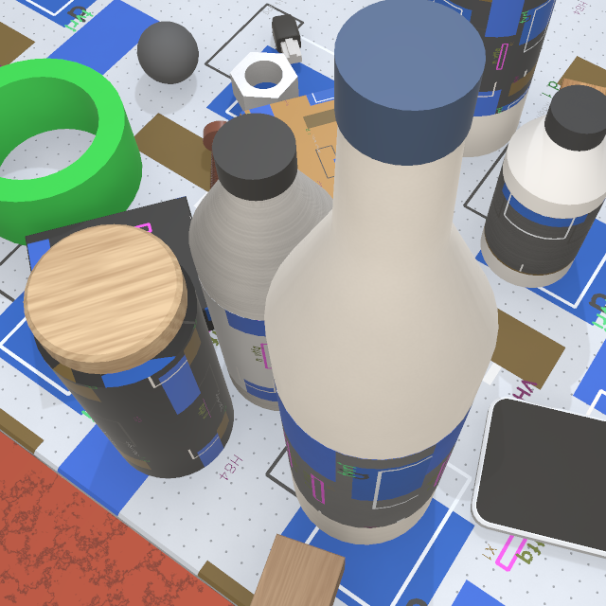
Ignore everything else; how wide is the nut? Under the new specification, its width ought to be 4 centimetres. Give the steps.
Depth ≈ 52.4 cm
Endpoints: (232, 85), (292, 69)
Span in pixels = √((292 − 232)² + (85 − 69)²) = 62 px
Focal length ≈ 800 px
Actual span = depth × span in pixels ÷ focal length = 52.4 × 62 ÷ 800 = 4.1 cm
